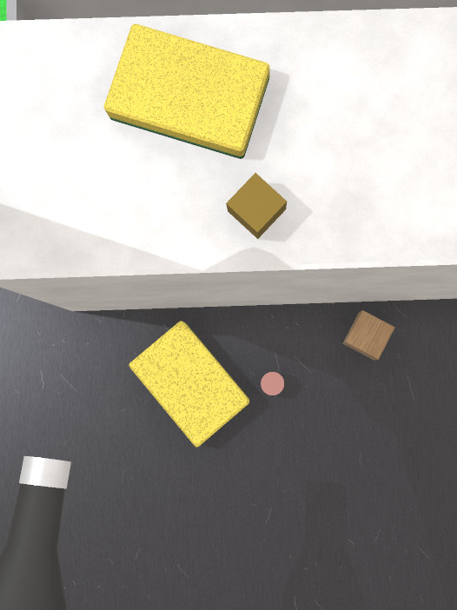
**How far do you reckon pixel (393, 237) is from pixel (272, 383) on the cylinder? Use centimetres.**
about 30.4 cm

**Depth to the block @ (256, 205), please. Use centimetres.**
about 59.7 cm

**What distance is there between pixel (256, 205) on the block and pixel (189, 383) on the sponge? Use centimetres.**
about 32.8 cm

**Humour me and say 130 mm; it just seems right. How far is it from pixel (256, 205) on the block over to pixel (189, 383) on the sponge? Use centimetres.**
about 32.8 cm

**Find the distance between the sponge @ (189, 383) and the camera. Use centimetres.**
about 88.3 cm

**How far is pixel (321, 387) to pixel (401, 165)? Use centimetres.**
about 35 cm

